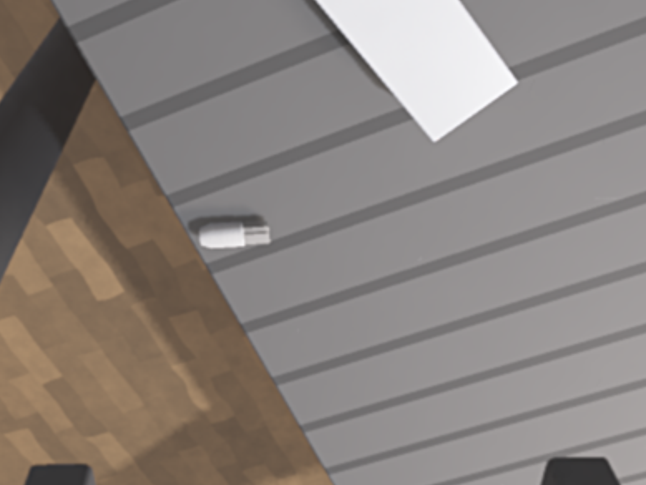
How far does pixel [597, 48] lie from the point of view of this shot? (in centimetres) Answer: 38.6
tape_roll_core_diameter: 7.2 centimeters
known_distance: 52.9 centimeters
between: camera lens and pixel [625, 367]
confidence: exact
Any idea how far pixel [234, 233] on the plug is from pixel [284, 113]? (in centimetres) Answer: 7.8
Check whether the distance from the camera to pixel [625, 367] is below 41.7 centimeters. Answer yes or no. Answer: No.
